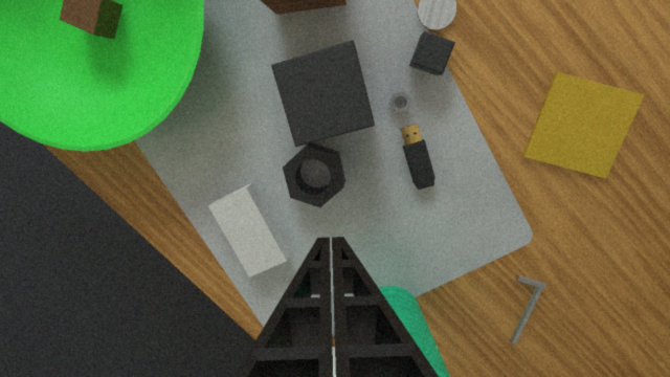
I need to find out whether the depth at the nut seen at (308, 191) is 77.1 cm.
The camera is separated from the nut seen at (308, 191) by 27 cm.
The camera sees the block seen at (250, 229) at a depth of 27.8 cm.
